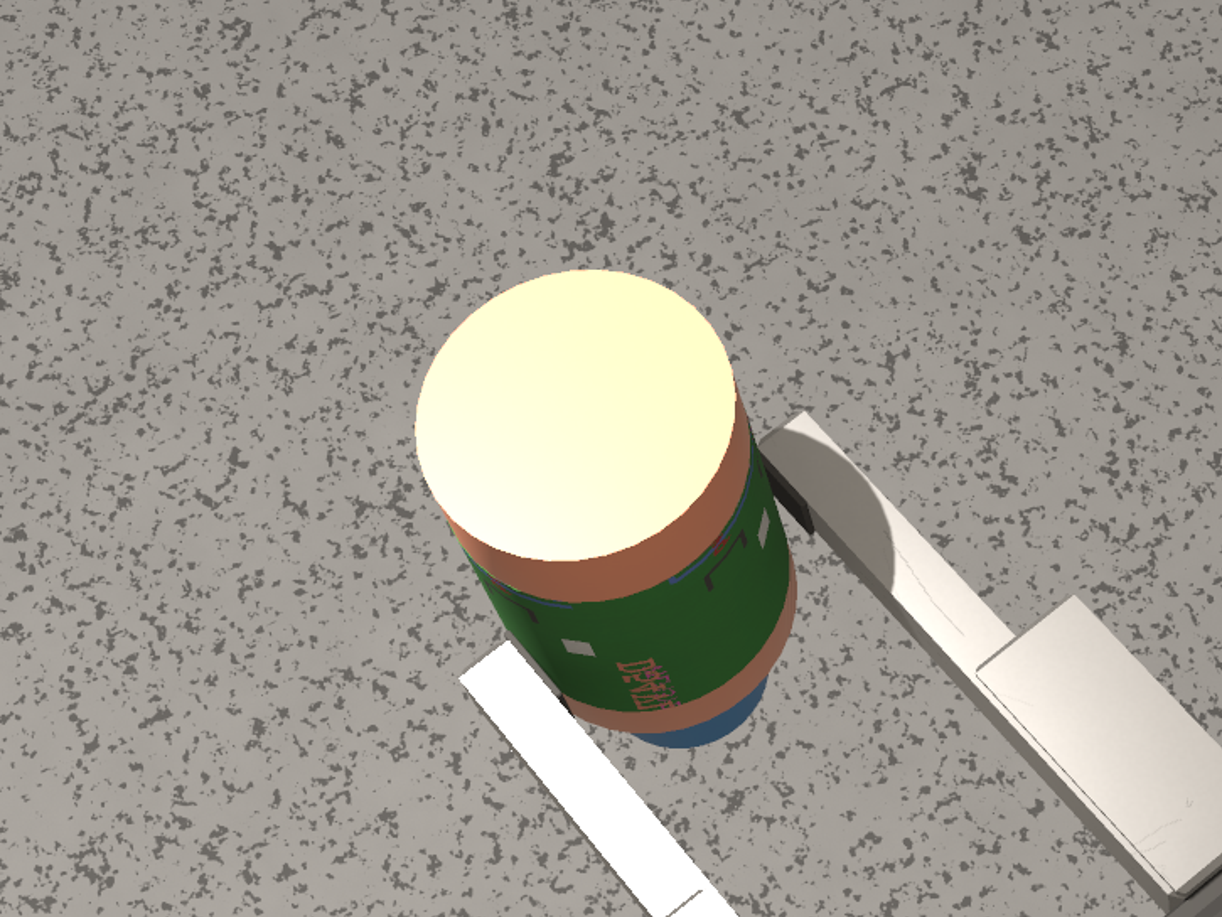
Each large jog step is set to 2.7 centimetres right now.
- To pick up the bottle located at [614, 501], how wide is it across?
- 4.7 centimetres.
